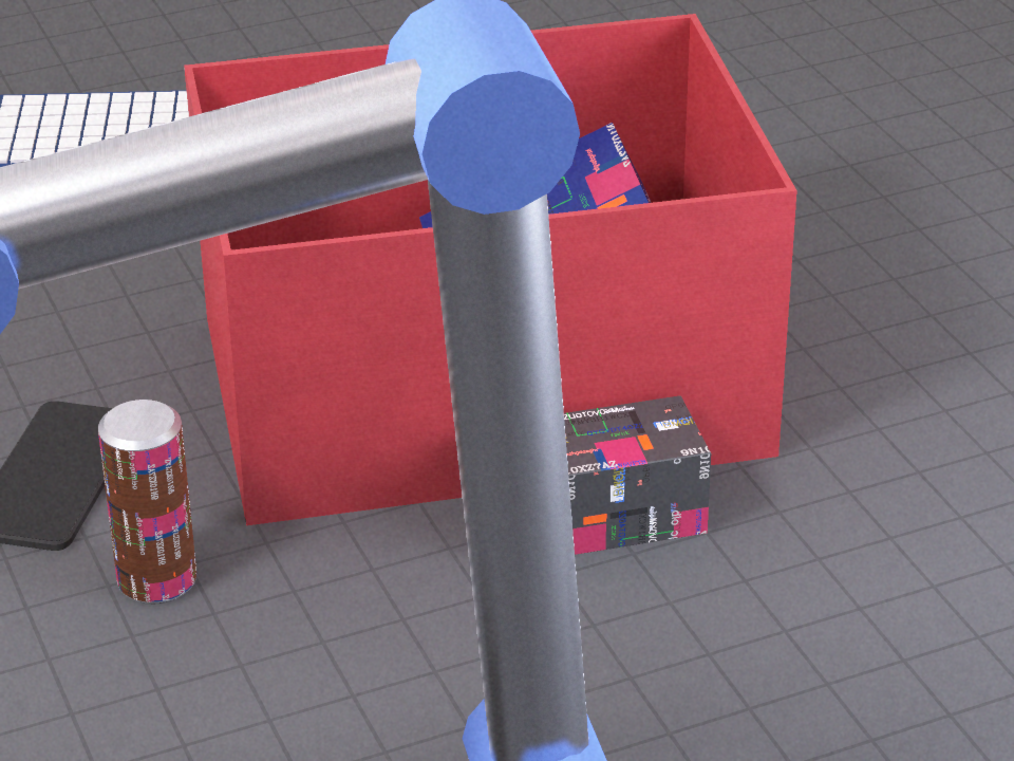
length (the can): 0.14m
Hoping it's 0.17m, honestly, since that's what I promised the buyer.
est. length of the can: 0.14m
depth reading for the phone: 1.77m
